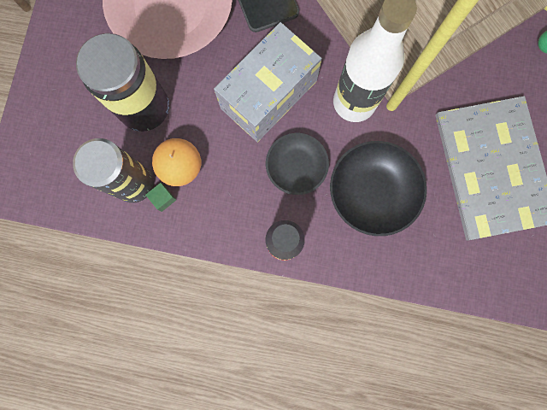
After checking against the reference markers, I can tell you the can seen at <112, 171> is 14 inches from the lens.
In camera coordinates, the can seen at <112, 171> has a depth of 14 inches.
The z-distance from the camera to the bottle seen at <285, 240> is 14.4 inches.
